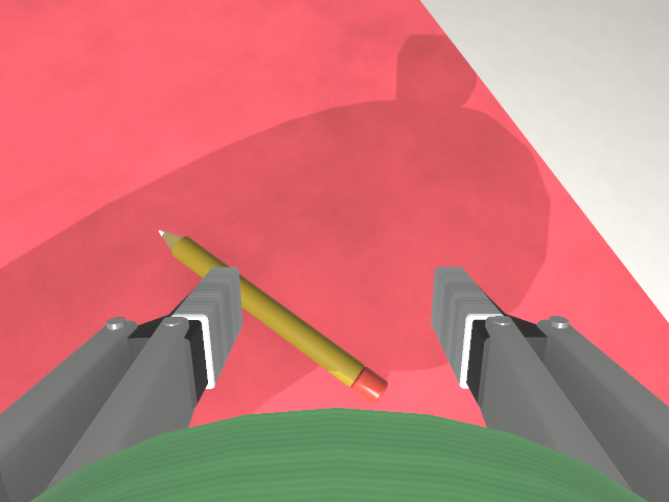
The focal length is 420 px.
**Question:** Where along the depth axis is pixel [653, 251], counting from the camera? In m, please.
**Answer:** 1.028

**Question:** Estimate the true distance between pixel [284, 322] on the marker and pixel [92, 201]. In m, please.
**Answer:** 0.117

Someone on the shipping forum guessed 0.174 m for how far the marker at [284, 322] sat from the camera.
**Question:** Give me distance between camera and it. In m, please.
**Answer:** 0.182

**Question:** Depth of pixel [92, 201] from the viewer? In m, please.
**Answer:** 0.211

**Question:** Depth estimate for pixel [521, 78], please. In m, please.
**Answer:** 1.242

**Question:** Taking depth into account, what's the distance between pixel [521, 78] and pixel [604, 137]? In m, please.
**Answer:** 0.285

